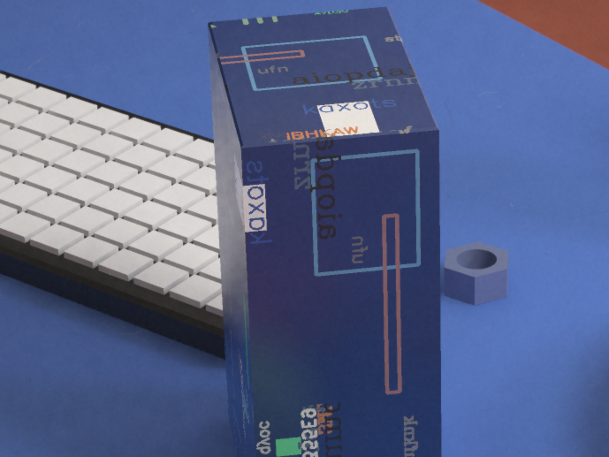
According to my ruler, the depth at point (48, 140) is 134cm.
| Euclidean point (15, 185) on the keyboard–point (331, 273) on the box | 34cm |
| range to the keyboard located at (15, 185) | 130cm |
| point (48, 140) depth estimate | 134cm |
